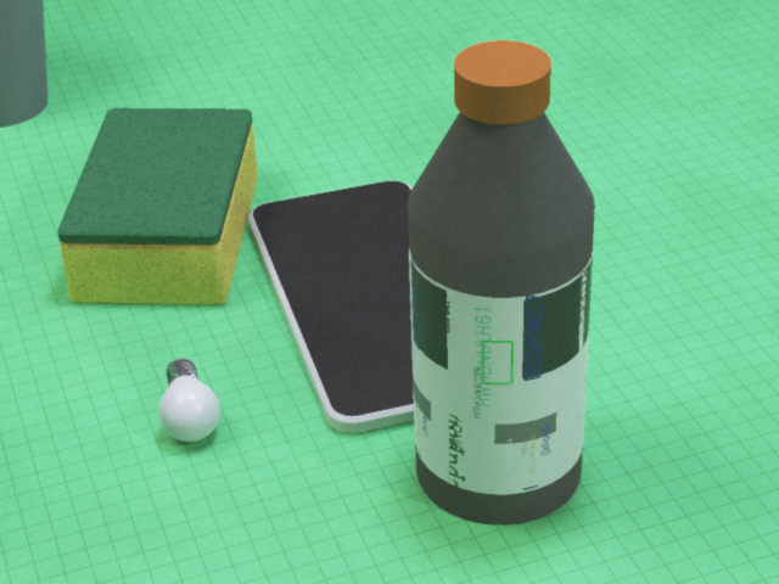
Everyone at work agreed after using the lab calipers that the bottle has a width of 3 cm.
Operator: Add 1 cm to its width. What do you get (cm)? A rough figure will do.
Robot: 4 cm
